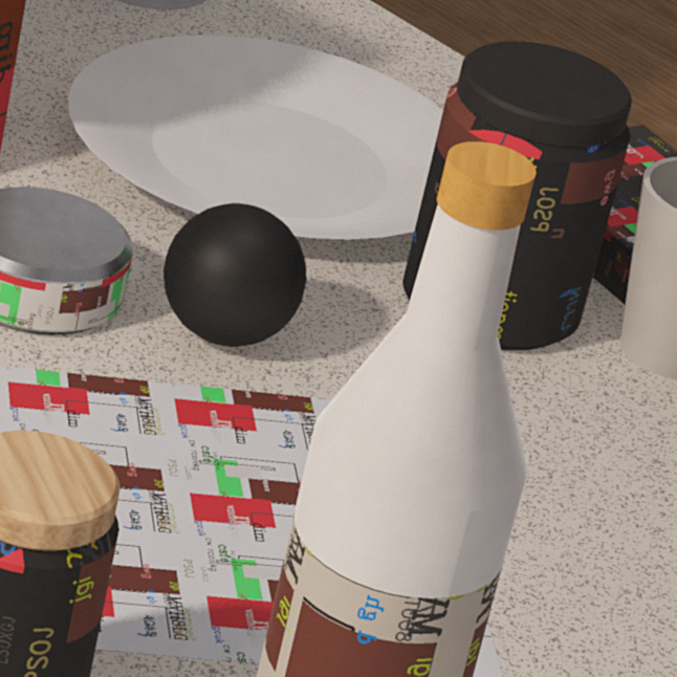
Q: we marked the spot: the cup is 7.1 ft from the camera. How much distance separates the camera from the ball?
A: 6.9 ft
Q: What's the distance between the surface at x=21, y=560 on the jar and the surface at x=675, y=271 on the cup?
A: 2 ft
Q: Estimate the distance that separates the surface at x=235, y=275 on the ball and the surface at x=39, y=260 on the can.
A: 0.4 ft
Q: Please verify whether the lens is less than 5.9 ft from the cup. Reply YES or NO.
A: NO
